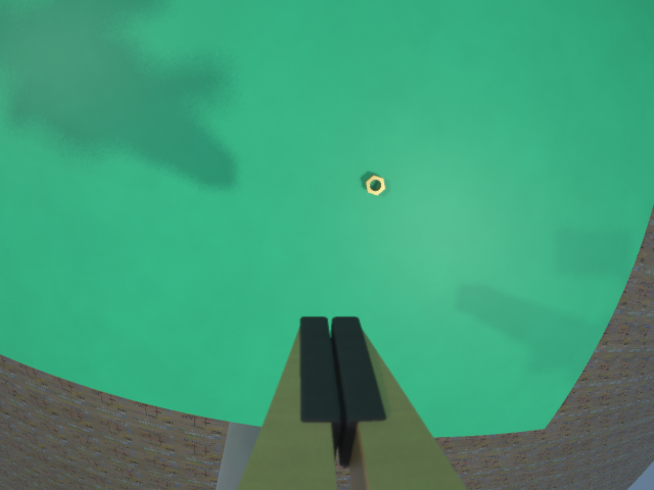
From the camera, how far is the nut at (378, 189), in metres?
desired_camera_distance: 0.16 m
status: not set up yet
0.19 m
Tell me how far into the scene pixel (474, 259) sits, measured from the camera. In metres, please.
0.213 m
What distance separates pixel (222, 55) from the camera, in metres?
0.161 m
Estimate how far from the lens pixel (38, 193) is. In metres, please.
0.175 m
